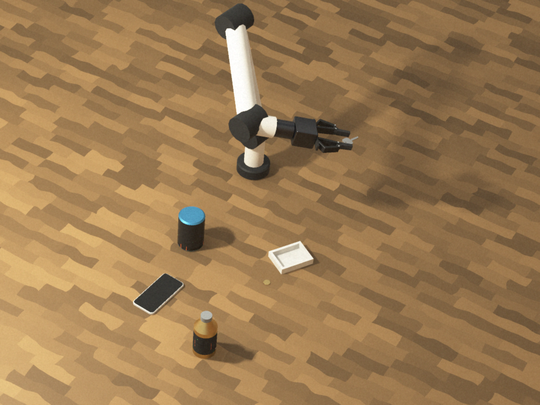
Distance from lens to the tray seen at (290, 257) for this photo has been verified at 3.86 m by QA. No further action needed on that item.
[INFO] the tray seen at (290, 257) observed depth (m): 3.86
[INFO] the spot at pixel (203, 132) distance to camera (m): 4.19
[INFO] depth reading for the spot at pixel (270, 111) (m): 4.28
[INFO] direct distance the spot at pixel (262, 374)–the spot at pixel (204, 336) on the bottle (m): 0.17
